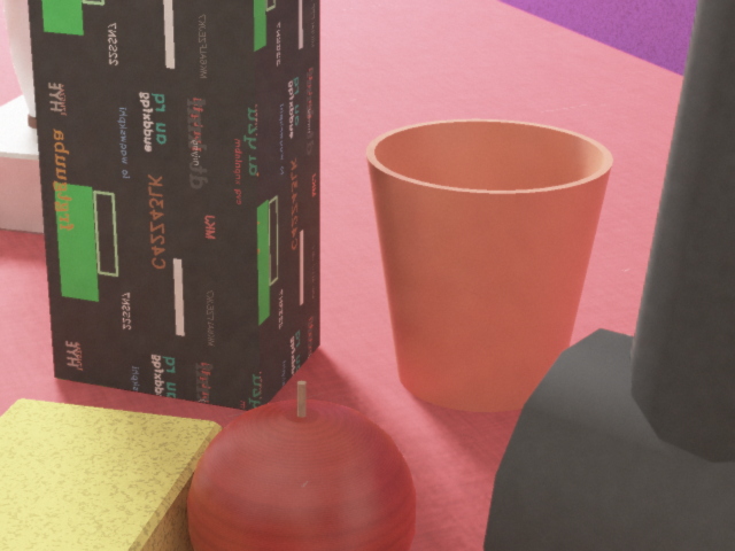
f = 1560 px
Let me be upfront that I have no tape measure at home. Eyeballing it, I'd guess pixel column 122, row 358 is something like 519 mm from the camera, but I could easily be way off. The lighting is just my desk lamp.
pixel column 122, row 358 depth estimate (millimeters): 583
